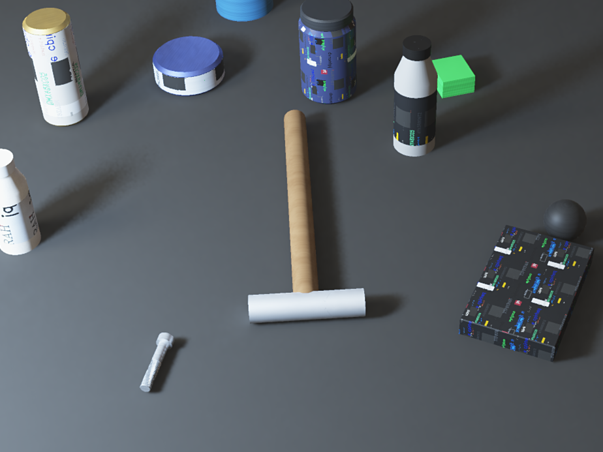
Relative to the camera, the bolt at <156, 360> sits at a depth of 1061 millimeters.
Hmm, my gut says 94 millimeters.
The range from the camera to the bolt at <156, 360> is 1061 millimeters.
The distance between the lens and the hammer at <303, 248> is 1145 millimeters.
